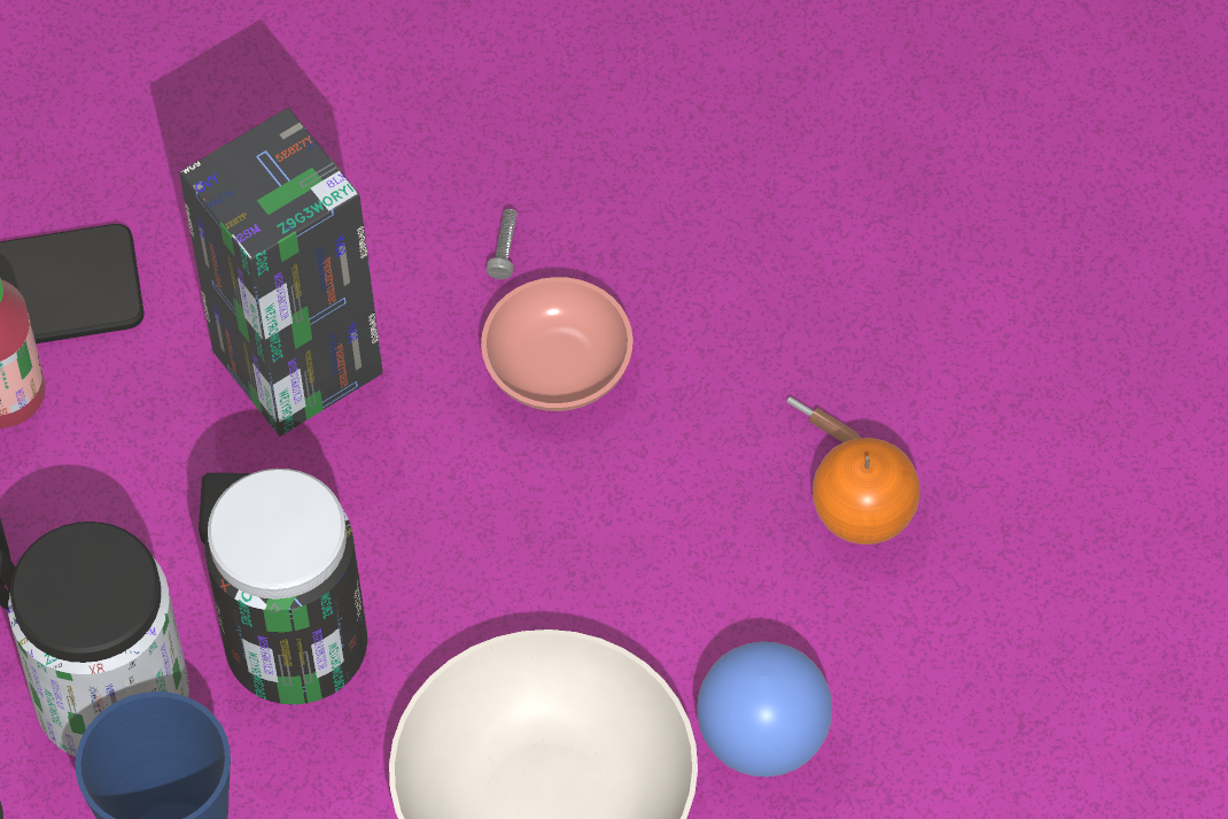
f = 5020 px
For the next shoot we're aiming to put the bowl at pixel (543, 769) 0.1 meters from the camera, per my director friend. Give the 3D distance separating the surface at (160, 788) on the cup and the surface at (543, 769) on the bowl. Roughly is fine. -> Roughly 0.2 meters.
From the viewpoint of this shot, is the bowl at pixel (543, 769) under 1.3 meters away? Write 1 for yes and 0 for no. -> 0
